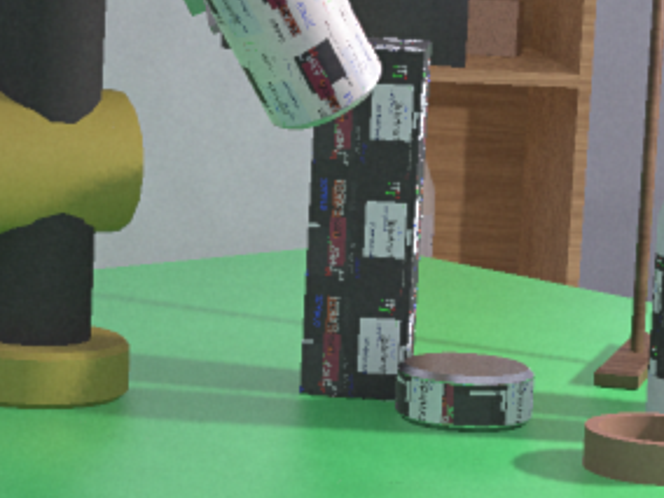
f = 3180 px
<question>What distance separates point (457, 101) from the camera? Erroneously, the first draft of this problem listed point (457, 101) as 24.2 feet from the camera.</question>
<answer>11.8 feet</answer>
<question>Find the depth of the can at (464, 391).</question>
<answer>6.4 feet</answer>
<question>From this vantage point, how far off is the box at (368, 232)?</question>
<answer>6.6 feet</answer>
